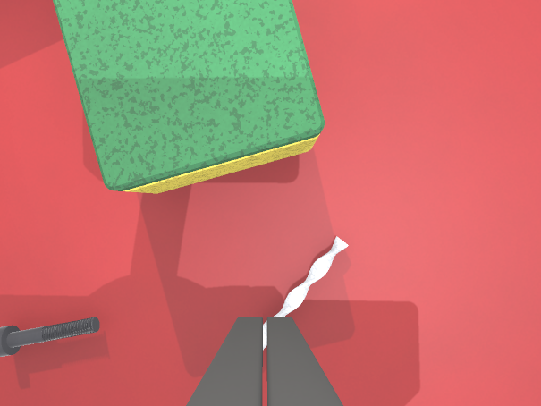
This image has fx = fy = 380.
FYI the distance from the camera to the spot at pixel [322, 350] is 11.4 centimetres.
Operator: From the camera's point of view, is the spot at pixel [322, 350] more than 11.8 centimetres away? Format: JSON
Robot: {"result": false}
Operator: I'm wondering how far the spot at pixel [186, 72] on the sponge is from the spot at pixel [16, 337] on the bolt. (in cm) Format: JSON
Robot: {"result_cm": 9.2}
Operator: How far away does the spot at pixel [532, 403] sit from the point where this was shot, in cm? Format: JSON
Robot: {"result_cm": 11.3}
